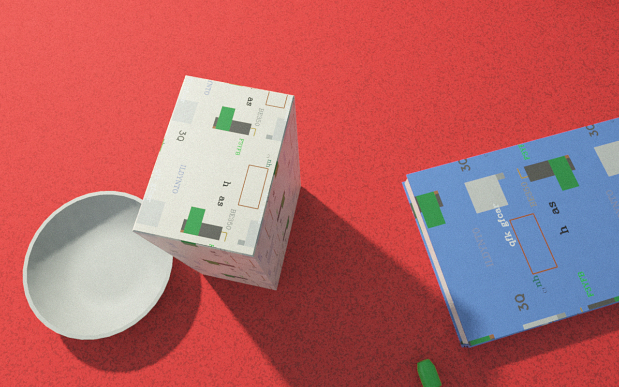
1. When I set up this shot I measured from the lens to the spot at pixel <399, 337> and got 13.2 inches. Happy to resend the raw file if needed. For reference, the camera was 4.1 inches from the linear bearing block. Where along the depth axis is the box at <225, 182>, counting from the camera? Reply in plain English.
The camera is separated from the box at <225, 182> by 8.7 inches.
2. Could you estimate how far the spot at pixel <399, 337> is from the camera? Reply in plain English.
The z-distance from the camera to the spot at pixel <399, 337> is 13.2 inches.
